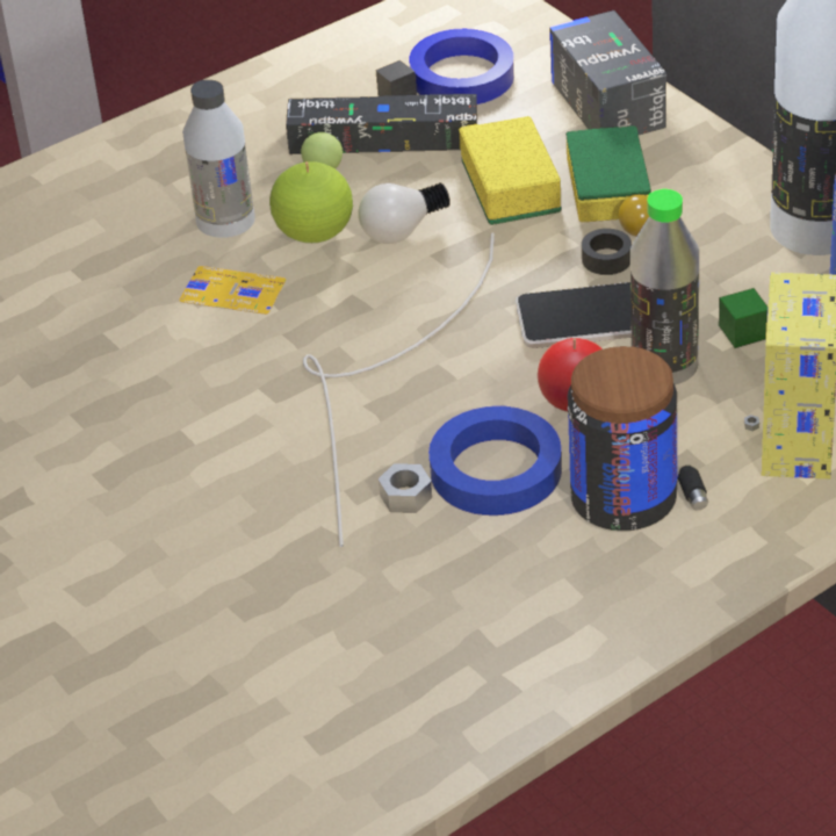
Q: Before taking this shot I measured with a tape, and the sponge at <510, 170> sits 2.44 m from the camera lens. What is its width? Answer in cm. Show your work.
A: Distance: about 244.0 cm (your figure)
Edges: (469, 177), (551, 162)
Span in the image = sqrt((551 - 469)^2 + (177 - 162)^2) = 83 px
Focal length: about 2550 px
Real span = distance * span in the image / focal length = 244.0 * 83 / 2550 = 7.9 cm
